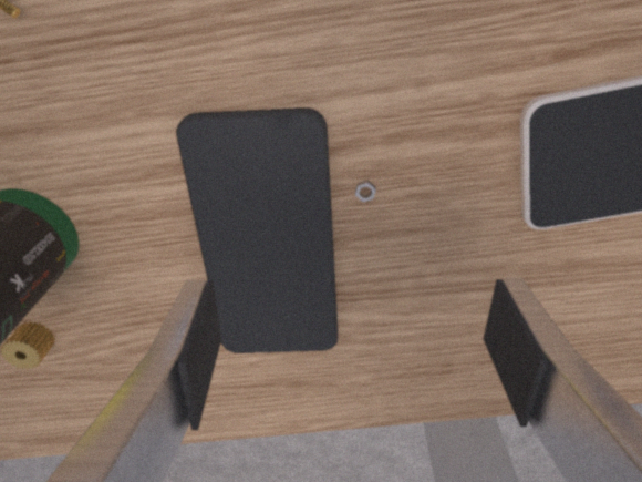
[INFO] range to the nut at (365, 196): 0.25 m
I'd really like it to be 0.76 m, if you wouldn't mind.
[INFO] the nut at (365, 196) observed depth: 0.25 m
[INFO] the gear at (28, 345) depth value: 0.289 m
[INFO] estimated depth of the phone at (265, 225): 0.255 m
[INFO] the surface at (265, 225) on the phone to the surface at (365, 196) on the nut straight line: 0.056 m
